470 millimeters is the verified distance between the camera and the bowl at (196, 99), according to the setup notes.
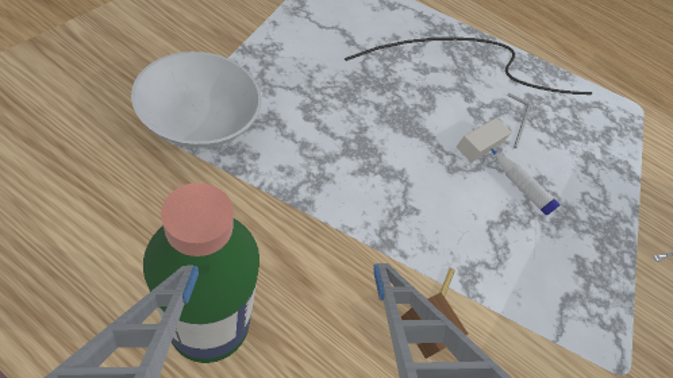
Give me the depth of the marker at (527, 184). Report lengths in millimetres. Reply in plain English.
490 millimeters.
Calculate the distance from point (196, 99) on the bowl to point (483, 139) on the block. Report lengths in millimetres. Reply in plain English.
I get 322 millimeters.
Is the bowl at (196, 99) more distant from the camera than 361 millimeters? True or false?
true
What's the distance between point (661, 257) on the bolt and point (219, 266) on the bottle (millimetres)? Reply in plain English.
It comes to 490 millimeters.
